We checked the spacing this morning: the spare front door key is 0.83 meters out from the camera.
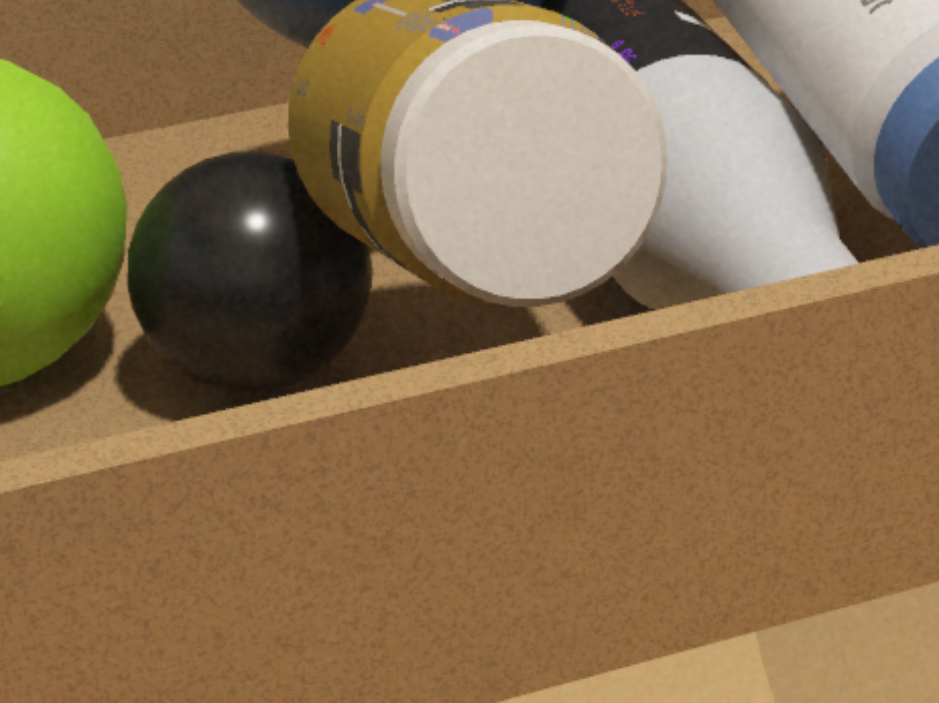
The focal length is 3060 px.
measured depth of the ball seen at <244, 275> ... 0.69 meters.
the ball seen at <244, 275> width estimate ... 0.05 meters.
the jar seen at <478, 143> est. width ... 0.062 meters.
